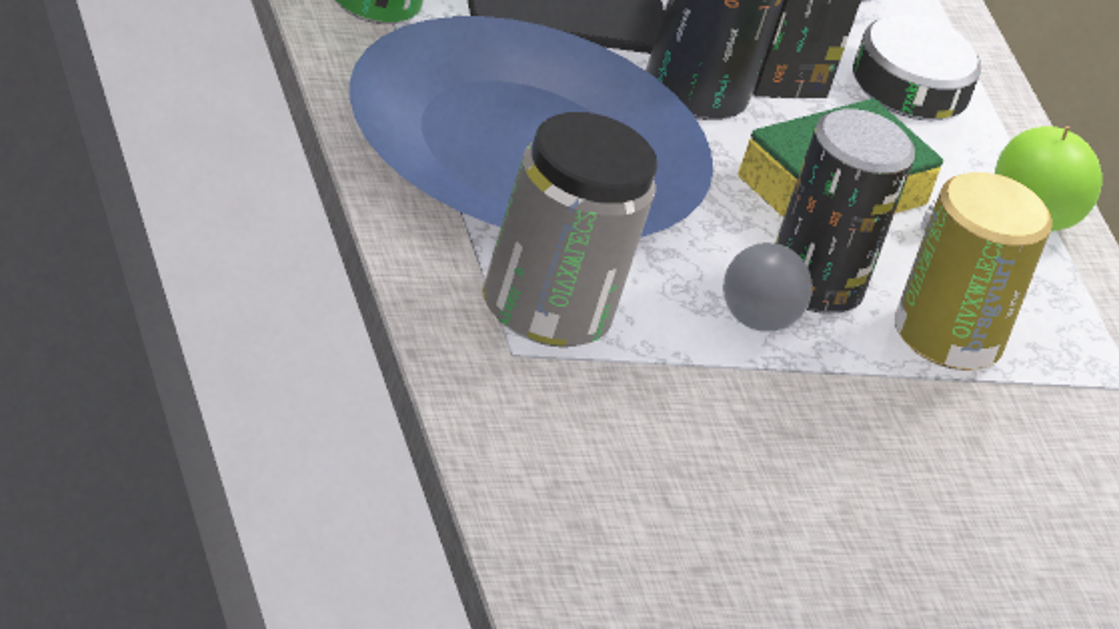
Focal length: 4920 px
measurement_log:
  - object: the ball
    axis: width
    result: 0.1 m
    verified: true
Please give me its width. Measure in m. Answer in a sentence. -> No need to estimate: it's 0.1 m.
